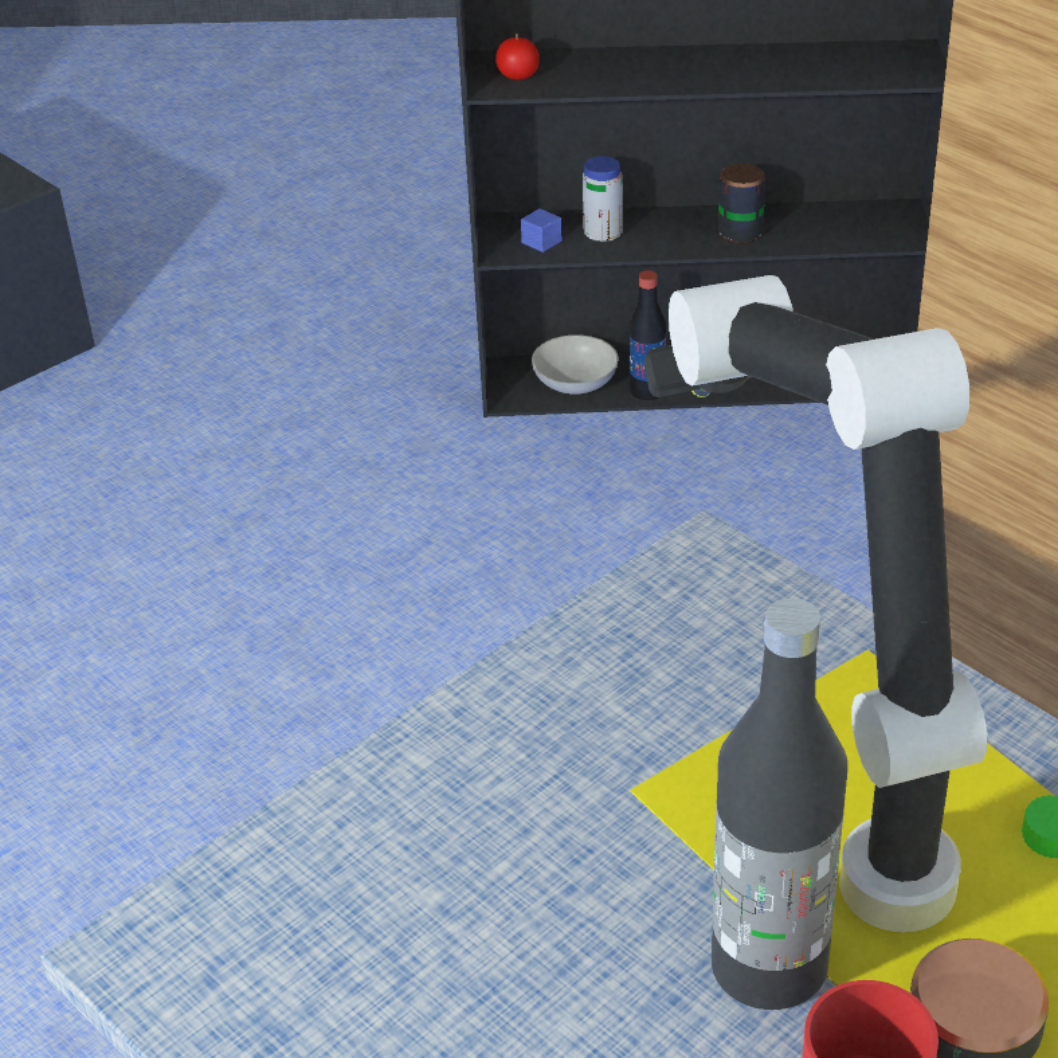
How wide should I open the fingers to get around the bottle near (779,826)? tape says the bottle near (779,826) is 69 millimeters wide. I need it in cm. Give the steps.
Real size = 6.9 cm (given)
No estimate is needed, so the answer is 6.9 cm.
